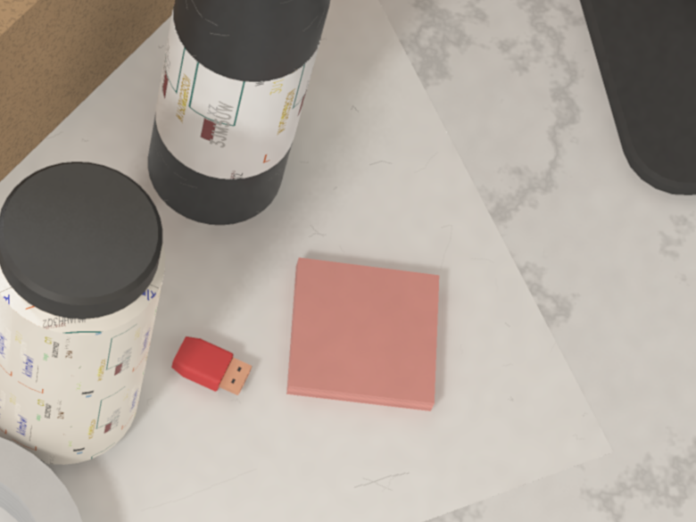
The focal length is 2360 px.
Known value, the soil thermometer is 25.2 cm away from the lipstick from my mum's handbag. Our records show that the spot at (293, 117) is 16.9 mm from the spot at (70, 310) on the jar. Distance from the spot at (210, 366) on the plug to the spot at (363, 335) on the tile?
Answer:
around 6.8 cm
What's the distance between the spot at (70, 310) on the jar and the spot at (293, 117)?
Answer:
About 16.9 cm, going by the photo. Is 16.9 mm a typo?
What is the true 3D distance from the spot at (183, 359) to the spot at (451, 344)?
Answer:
around 11.9 cm
